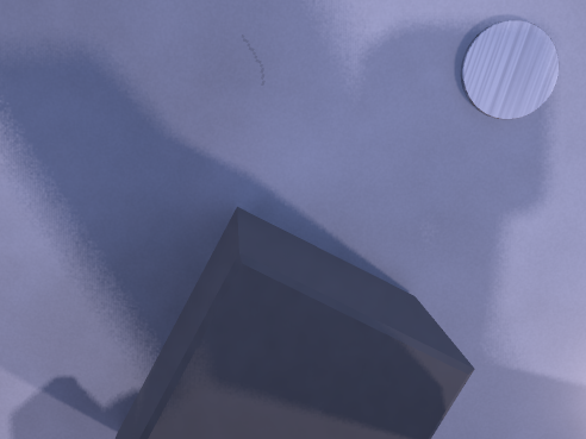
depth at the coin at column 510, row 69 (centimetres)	17
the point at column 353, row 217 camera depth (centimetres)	17
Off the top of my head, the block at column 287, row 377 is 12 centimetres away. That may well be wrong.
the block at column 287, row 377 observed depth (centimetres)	13
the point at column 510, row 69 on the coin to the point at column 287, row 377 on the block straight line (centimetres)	10
